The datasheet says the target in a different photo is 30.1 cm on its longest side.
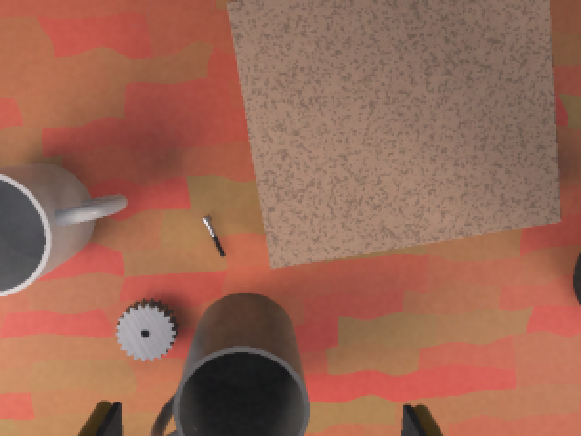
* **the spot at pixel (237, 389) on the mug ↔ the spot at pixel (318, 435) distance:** 8 cm
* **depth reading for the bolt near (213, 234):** 41.4 cm
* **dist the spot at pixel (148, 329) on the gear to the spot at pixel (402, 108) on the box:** 24 cm
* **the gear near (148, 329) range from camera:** 40.9 cm
